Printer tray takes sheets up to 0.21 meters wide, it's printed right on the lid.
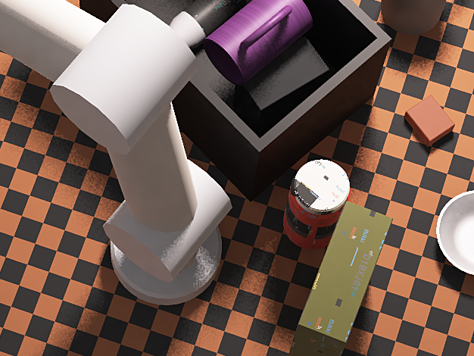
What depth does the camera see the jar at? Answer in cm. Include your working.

Real size ≈ 6.0 cm
Edges: (289, 192), (339, 215)
Size in the image = √((339 − 289)² + (215 − 192)²) = 55 px
Focal length ≈ 1890 px
Depth = focal length × real size ÷ size in the image = 1890 × 6.0 ÷ 55 = 206.2 cm
